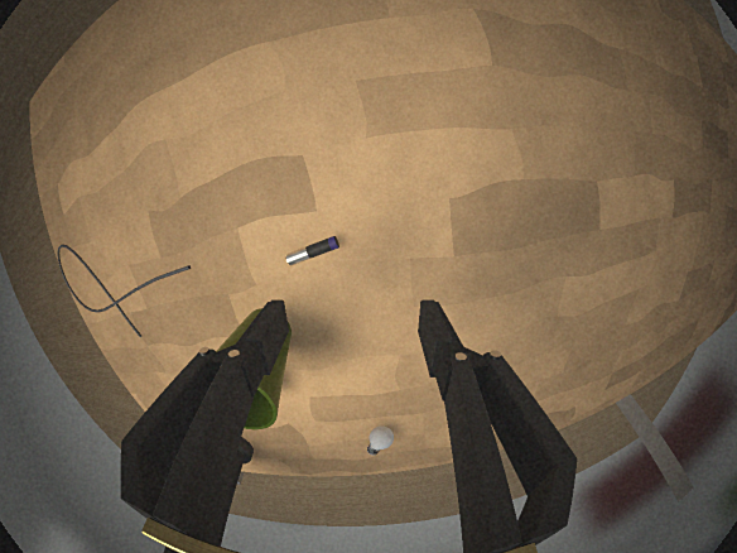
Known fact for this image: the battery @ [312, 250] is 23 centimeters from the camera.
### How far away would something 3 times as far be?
69 centimeters.

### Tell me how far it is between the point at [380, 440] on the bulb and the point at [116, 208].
43.5 centimeters.

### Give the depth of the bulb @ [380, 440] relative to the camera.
31.9 centimeters.

